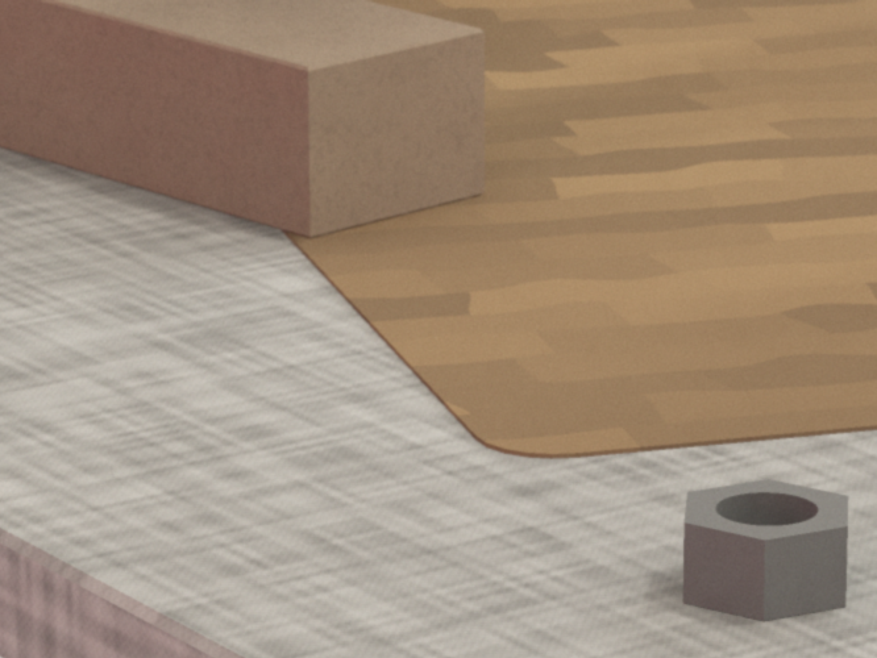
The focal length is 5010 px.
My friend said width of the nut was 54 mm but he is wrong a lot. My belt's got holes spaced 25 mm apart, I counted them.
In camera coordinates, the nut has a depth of 970 mm.
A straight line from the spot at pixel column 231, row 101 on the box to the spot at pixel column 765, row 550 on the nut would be 309 mm long.
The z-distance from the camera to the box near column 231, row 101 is 1228 mm.
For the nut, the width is 32 mm.
